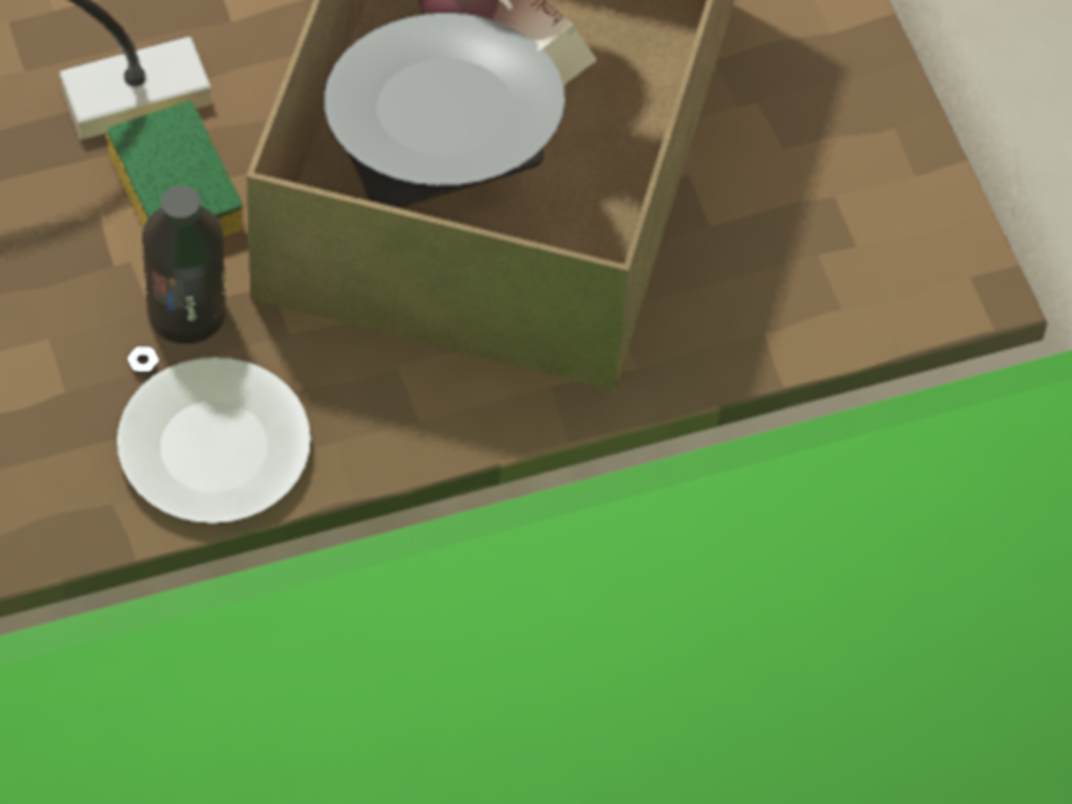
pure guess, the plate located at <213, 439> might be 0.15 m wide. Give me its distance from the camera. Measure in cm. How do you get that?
Actual span: about 14.6 cm
Endpoints: (119, 439), (307, 439)
Apparent span = 307 - 119 = 188 px
Focal length: about 3920 px
Distance = focal length * actual span / apparent span = 3920 * 14.6 / 188 = 304.4 cm
